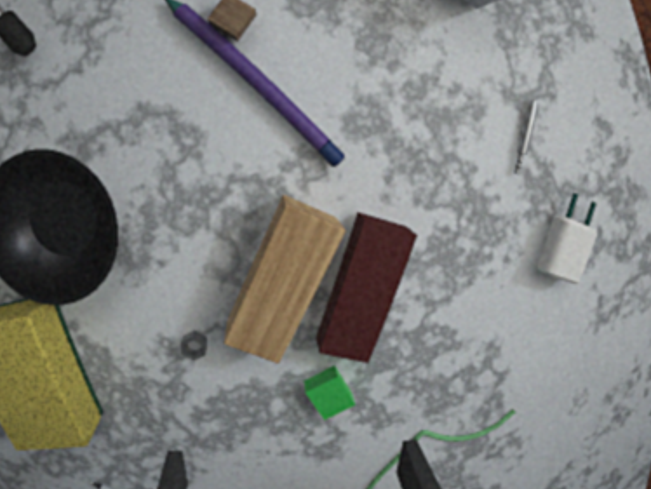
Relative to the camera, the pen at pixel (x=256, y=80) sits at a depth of 23 cm.
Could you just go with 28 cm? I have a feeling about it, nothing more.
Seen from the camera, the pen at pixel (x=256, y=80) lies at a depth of 23 cm.
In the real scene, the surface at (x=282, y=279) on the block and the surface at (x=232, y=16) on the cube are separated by 14 cm, point to point.
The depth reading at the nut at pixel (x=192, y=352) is 28 cm.
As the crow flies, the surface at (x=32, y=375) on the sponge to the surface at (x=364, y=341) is 21 cm.
